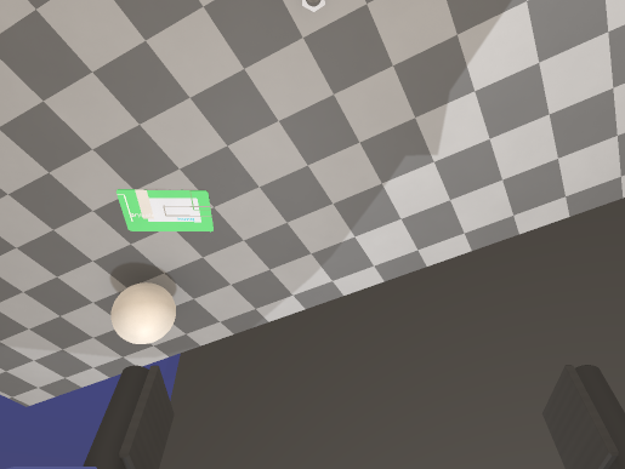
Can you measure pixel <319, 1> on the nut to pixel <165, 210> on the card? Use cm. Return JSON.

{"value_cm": 24.8}

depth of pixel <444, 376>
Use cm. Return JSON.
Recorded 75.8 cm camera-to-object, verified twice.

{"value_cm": 75.8}

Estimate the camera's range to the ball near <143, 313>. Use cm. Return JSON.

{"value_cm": 49.2}

